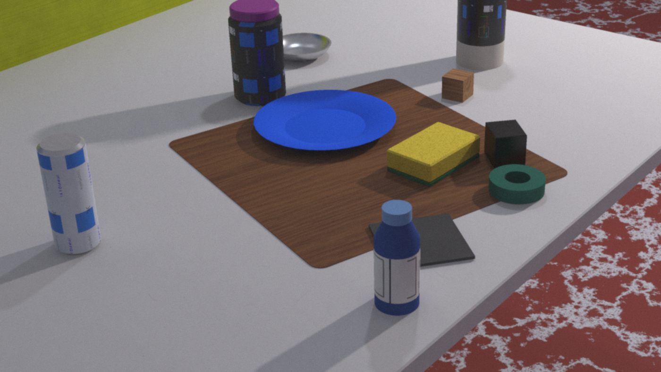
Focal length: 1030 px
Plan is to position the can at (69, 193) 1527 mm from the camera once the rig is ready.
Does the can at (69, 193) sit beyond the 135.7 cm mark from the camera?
No.
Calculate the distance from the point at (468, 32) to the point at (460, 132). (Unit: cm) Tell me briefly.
Somewhere around 30.1 cm.
